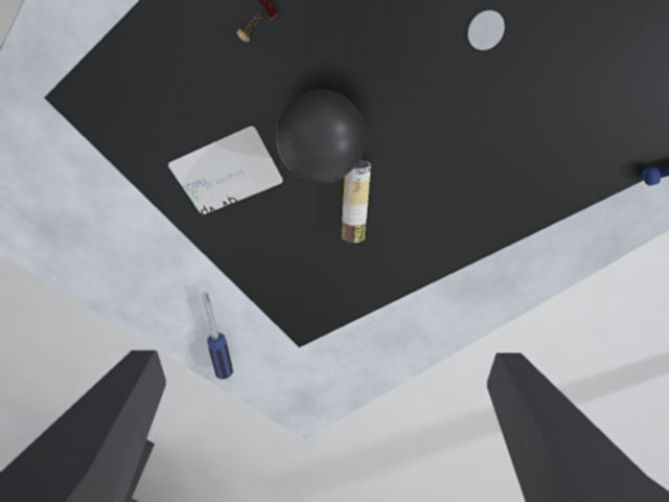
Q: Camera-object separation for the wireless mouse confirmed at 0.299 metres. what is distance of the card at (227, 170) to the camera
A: The camera sees the card at (227, 170) at a depth of 0.362 metres.
